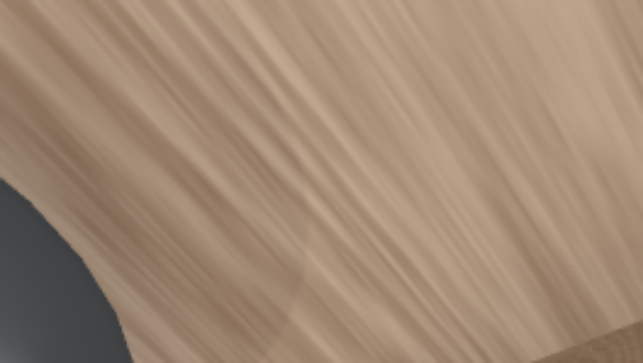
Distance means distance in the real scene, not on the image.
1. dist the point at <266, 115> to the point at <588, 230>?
74 mm
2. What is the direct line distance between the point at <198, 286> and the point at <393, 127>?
64 mm
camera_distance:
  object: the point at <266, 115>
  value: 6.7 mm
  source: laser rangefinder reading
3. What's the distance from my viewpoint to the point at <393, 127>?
233 mm
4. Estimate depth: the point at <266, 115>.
I think there's been a mix-up: it looks like 233 mm, not 6.7 mm.
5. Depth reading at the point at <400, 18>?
216 mm
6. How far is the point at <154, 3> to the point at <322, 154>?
46 mm
